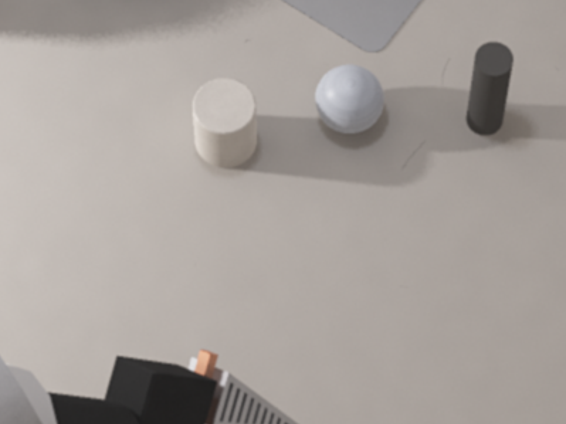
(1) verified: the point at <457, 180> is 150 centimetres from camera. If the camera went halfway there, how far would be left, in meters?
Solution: 0.75m
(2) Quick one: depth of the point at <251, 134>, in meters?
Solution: 1.48m
